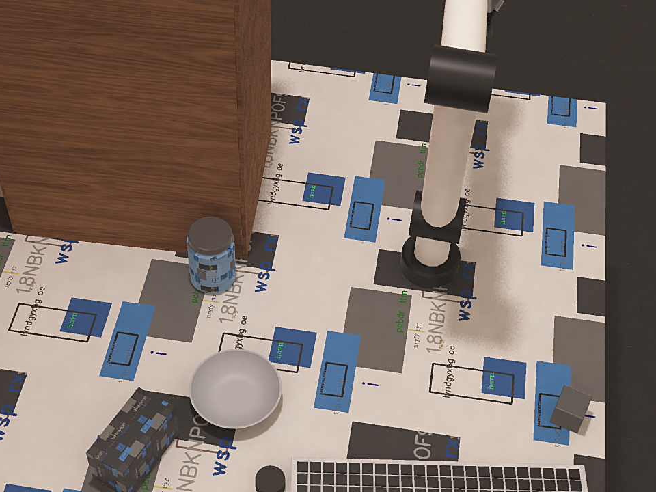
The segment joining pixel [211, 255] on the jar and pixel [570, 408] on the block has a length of 0.6 m.
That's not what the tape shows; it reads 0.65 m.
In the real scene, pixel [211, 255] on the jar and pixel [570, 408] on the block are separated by 0.65 m, point to point.
